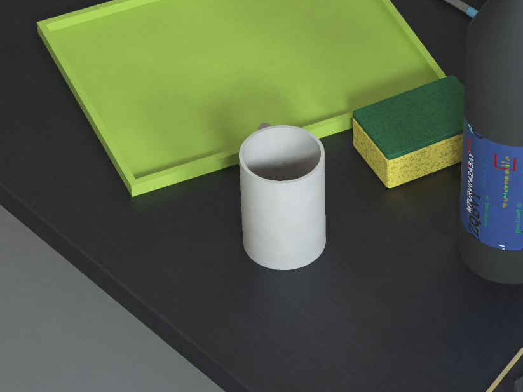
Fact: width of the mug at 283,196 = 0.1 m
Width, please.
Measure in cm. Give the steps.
Real size ≈ 10.0 cm (your figure)
No estimate is needed, so the answer is 10.0 cm.
